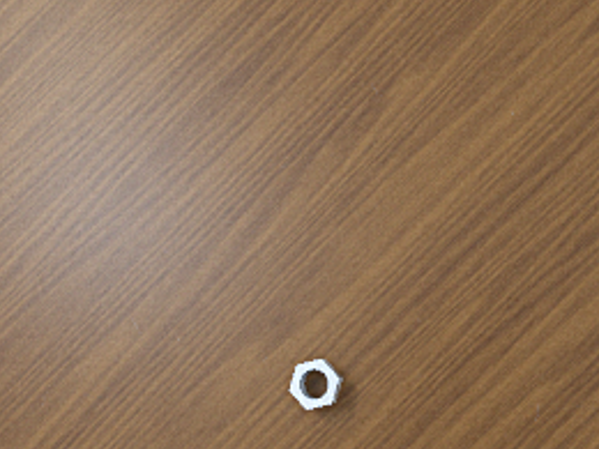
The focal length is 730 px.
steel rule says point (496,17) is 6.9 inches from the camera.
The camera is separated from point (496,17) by 6.9 inches.
